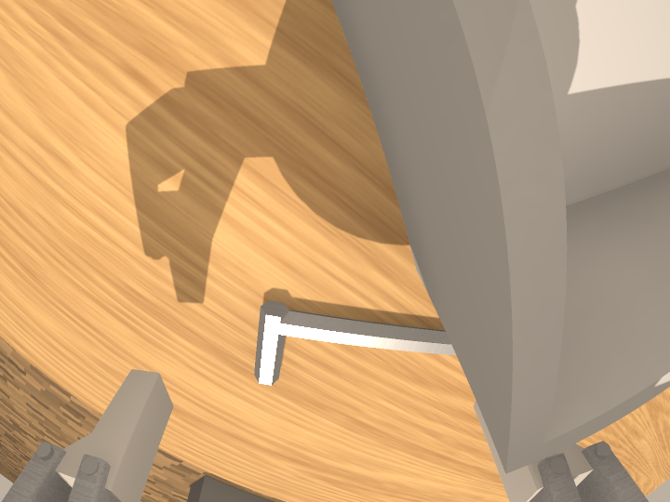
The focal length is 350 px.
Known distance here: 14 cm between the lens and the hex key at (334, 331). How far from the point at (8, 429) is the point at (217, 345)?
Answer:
~341 cm
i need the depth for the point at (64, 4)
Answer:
~8.5 cm
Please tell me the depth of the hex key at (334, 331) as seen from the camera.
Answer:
14 cm
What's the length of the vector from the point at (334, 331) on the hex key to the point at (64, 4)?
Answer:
~18.2 cm
